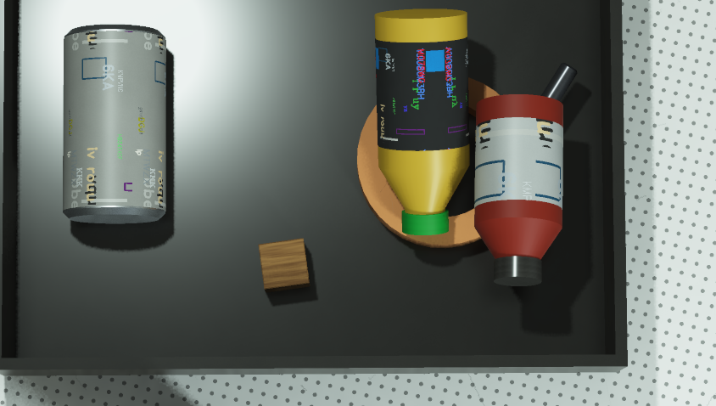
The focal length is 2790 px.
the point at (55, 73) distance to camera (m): 1.84
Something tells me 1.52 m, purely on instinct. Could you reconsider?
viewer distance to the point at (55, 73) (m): 1.84
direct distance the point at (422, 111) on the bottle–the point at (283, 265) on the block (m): 0.14
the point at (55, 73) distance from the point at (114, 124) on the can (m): 0.09
